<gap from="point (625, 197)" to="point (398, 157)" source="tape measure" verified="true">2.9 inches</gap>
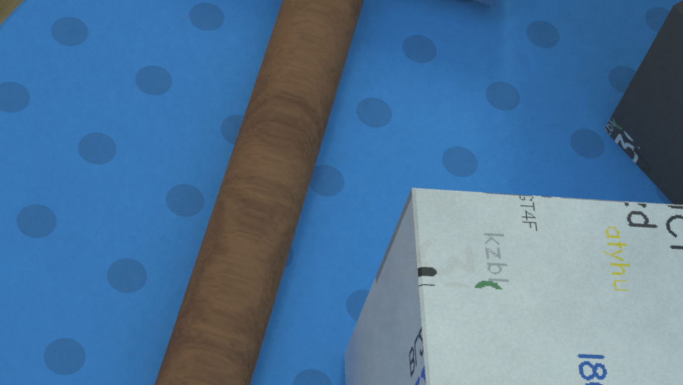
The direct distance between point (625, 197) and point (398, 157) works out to 2.9 inches.
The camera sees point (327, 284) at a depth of 19.2 inches.
